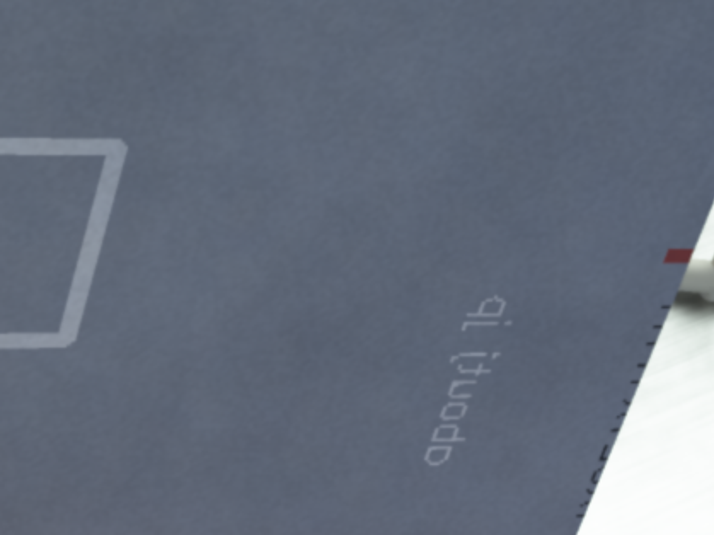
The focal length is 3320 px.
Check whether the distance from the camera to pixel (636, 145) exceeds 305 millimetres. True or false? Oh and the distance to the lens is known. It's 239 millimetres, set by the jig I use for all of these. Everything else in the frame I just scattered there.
False.
